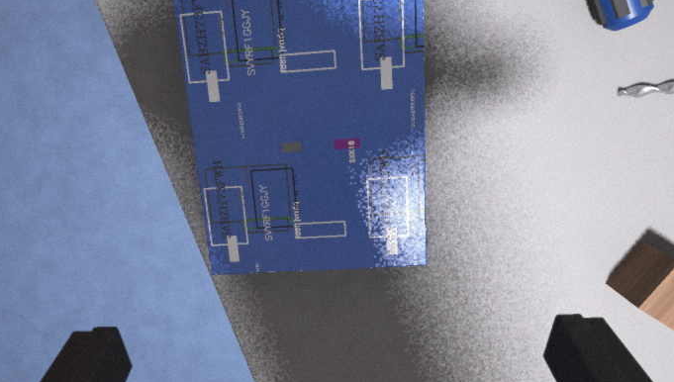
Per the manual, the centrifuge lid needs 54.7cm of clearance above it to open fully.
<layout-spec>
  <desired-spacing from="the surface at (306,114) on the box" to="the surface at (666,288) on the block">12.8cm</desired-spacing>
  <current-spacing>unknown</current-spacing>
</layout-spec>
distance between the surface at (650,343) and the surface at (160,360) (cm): 131.6
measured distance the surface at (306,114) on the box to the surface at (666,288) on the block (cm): 17.5
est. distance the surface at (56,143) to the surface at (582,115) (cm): 126.2
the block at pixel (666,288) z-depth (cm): 20.4
